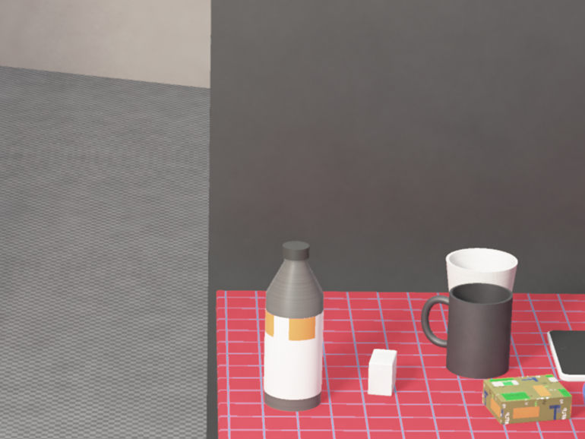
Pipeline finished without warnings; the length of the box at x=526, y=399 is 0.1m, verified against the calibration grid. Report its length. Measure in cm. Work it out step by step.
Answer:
Actual size: about 10.0 cm (as stated)
So the length is 10.0 cm.
